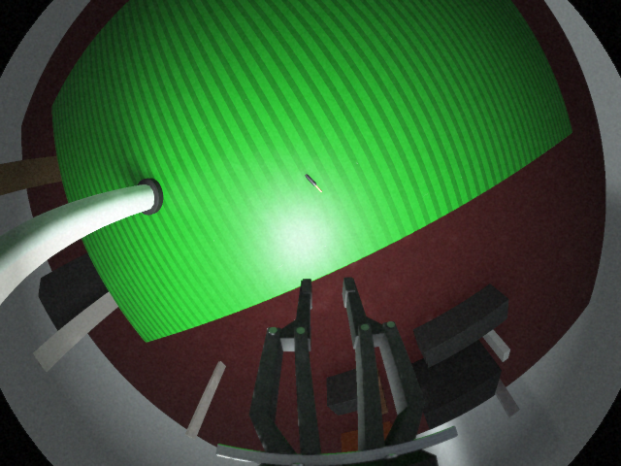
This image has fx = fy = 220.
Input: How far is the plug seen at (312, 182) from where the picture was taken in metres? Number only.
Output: 0.4
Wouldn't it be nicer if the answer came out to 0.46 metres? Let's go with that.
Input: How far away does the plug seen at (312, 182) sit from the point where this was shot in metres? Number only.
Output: 0.4
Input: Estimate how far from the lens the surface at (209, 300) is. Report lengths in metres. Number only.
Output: 0.498
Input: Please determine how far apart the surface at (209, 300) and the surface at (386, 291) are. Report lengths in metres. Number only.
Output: 1.262
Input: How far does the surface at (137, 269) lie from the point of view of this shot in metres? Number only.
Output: 0.488
